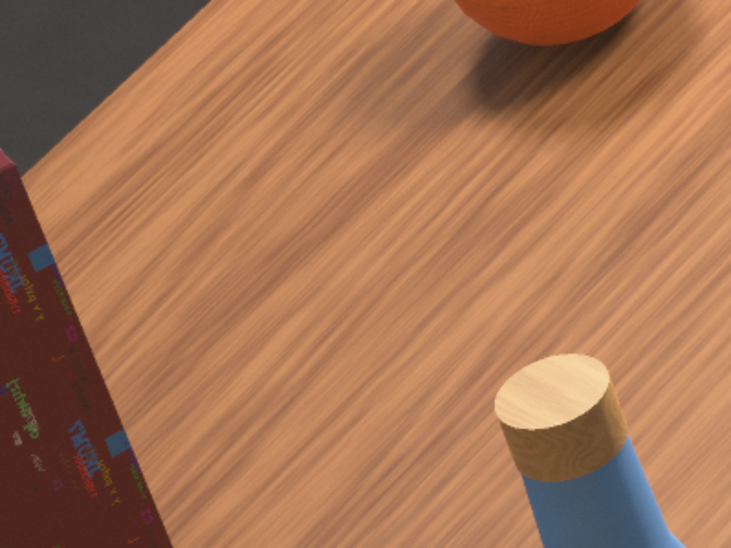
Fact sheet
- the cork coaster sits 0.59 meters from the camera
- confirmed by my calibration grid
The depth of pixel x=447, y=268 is 2.1 meters.
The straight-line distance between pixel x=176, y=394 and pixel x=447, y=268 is 0.1 meters.
